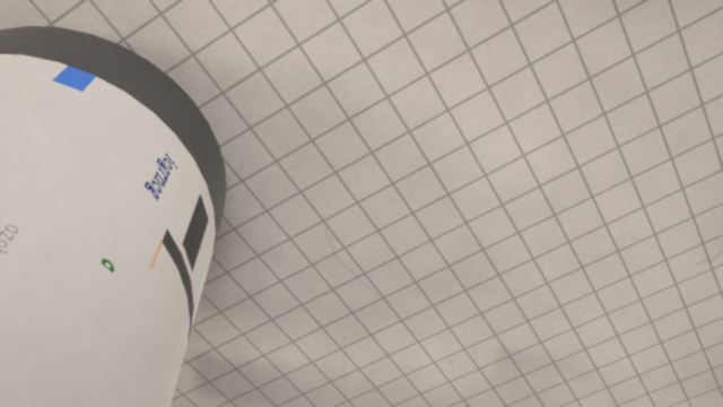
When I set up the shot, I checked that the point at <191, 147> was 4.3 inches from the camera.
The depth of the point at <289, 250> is 5.5 inches.
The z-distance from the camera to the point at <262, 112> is 4.7 inches.
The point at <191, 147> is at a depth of 4.3 inches.
